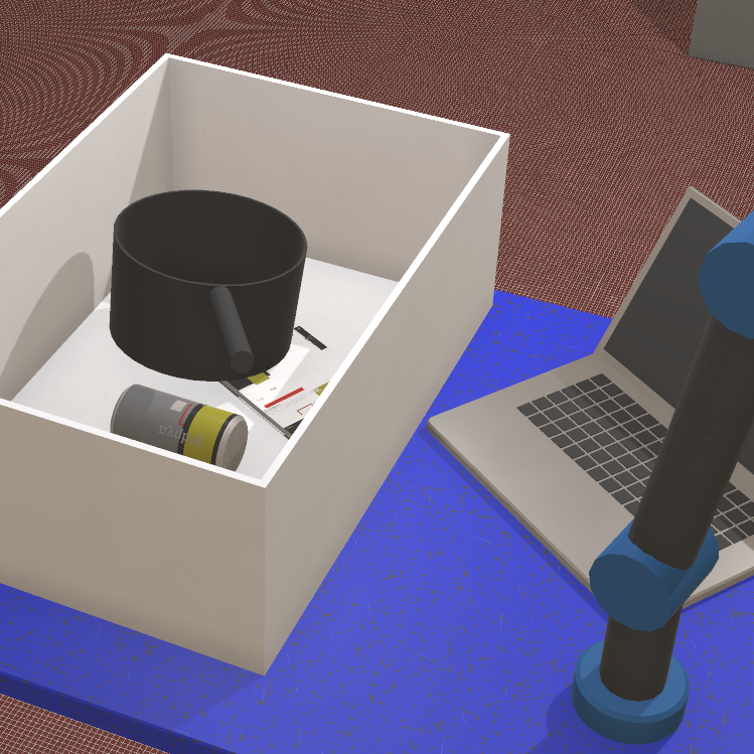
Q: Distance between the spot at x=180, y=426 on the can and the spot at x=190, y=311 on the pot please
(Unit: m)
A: 0.12
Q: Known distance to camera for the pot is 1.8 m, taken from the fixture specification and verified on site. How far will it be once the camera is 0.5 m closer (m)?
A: 1.3
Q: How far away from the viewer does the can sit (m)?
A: 1.75
